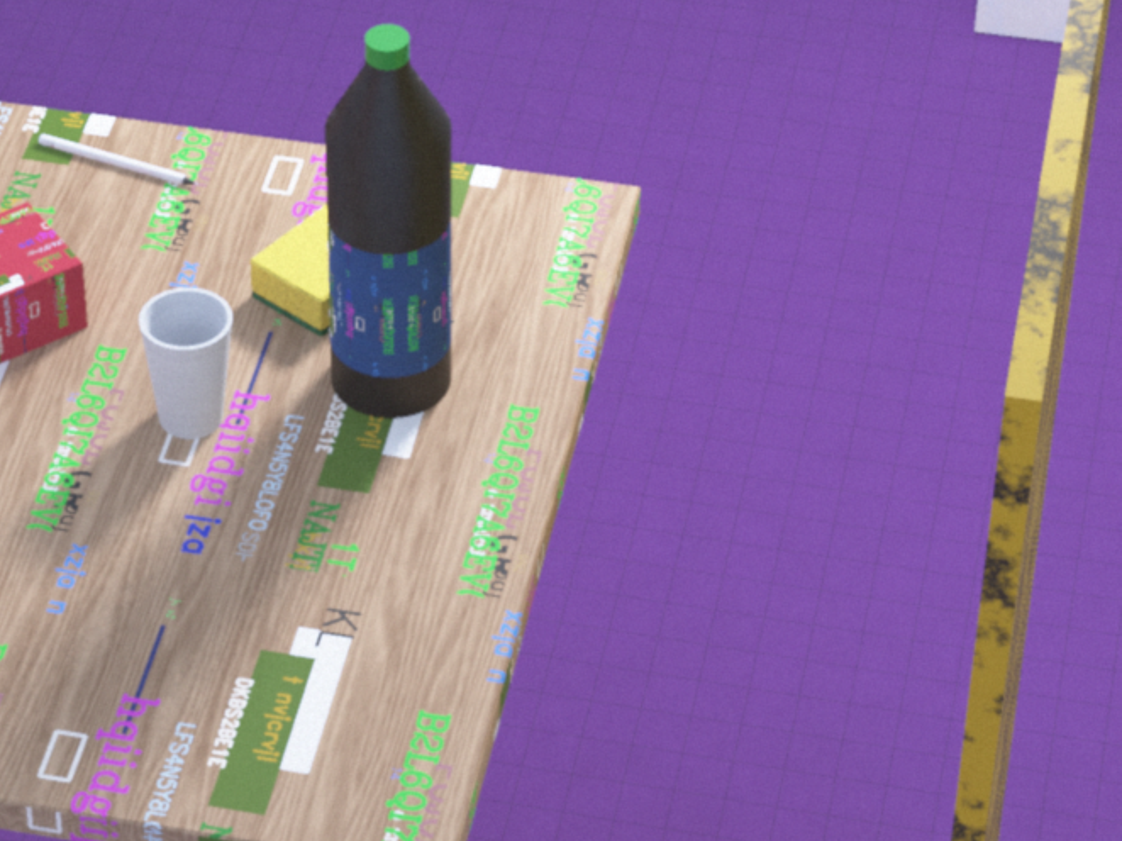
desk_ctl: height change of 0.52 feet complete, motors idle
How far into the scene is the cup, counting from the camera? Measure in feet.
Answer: 9 feet
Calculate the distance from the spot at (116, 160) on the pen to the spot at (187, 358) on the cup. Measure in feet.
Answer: 1 foot
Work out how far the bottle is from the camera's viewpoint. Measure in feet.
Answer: 9 feet
